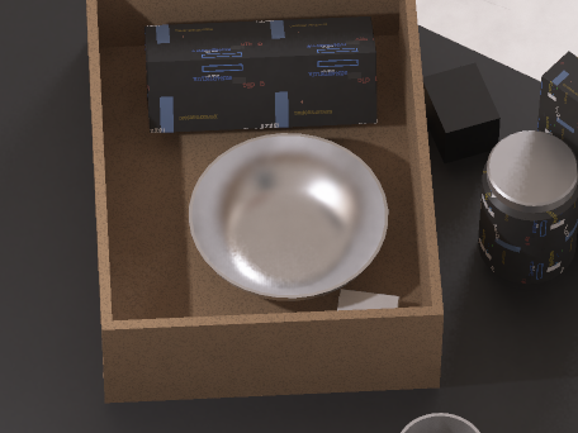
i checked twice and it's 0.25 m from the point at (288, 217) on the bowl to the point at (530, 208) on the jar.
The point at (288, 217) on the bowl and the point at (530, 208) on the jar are 0.25 m apart.
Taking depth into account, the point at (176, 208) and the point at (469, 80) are 0.29 m apart.
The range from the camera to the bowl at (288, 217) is 4.86 m.
